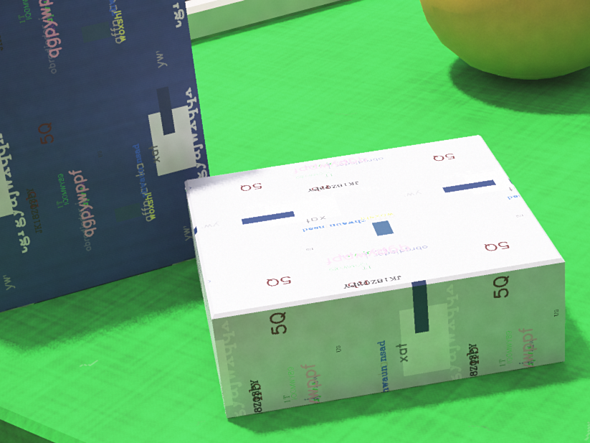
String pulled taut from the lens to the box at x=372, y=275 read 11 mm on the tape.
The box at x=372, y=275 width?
82 mm
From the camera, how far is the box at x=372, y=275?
I think there's been a mix-up: it looks like 324 mm, not 11 mm.
